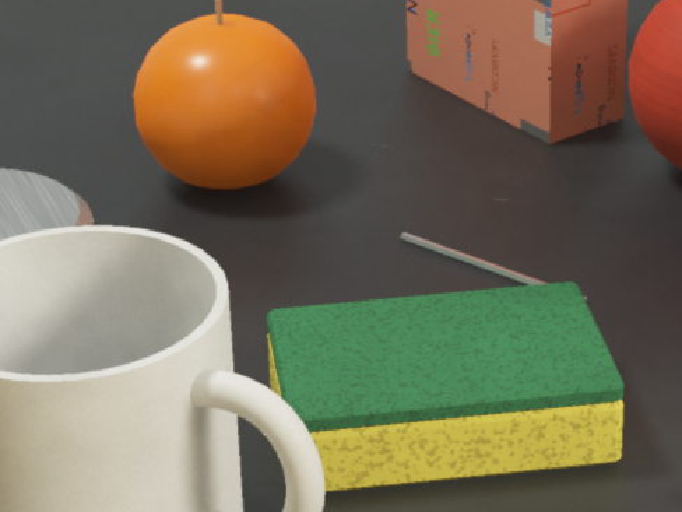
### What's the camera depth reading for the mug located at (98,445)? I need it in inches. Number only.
22

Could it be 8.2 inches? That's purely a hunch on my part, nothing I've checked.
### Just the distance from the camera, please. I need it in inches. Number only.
22

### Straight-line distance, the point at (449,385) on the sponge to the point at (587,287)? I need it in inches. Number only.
4.8

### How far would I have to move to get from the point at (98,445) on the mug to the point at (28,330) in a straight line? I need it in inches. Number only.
3.2

